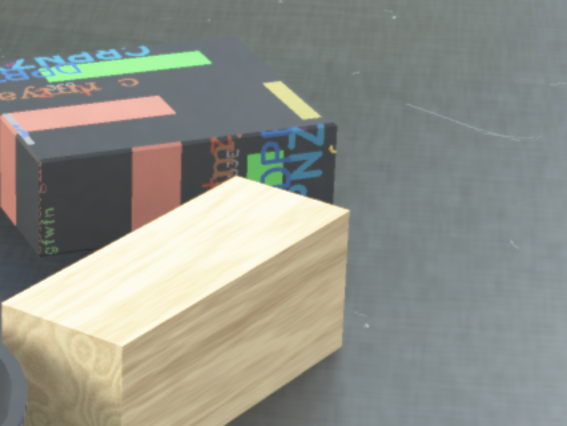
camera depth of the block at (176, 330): 52.8 cm
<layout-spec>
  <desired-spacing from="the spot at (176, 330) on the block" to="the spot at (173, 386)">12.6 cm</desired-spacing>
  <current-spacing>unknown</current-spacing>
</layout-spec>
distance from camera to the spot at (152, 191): 64 cm
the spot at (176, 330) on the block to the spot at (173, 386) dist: 1.4 cm
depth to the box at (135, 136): 64.1 cm
